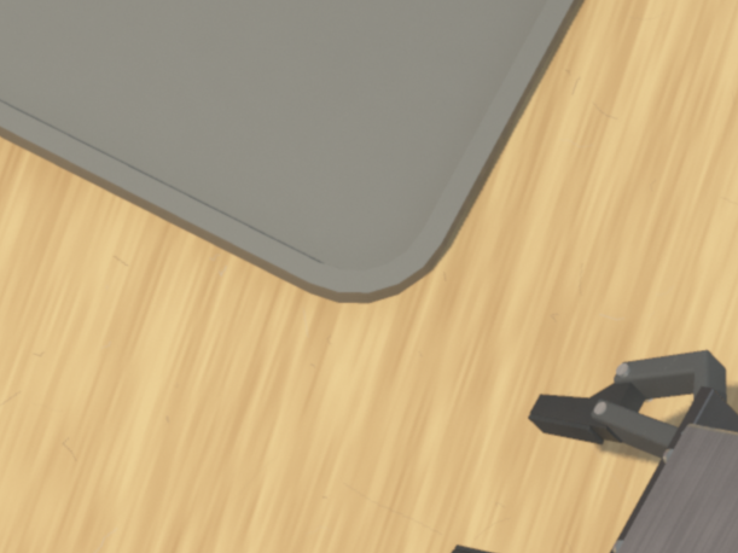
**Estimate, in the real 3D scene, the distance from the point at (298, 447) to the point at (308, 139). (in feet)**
0.4 ft.

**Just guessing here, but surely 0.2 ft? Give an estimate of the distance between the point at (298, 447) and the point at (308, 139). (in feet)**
0.4 ft.

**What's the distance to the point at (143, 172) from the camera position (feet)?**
7 ft.

